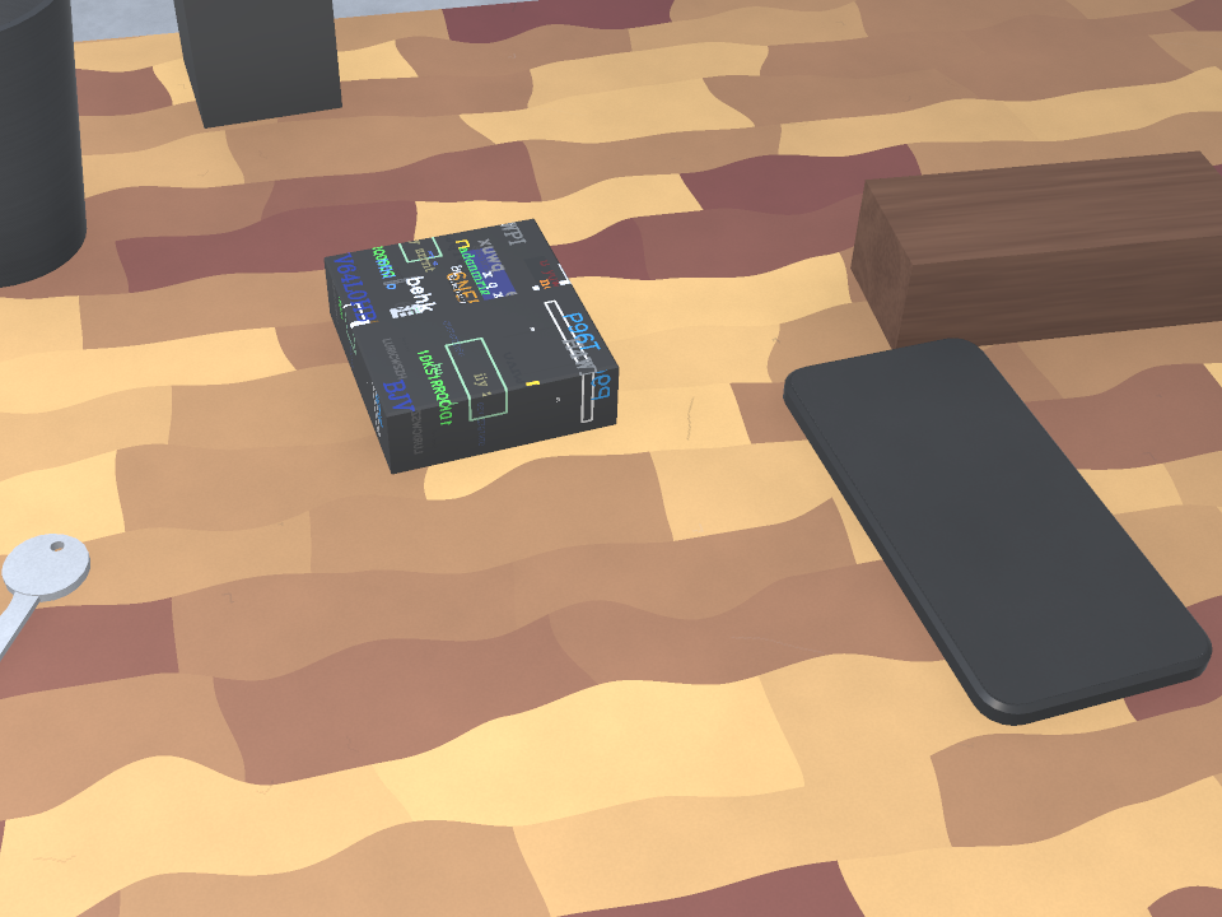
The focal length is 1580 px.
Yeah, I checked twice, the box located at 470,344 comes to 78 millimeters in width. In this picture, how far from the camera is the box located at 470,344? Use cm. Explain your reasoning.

Real size ≈ 7.8 cm (as stated)
Edge pixels: (350, 367), (588, 314)
Size in pixels = √((588 - 350)² + (367 - 314)²) = 244 px
Distance = focal length × real size / size in pixels = 1580 × 7.8 / 244 = 50.5 cm
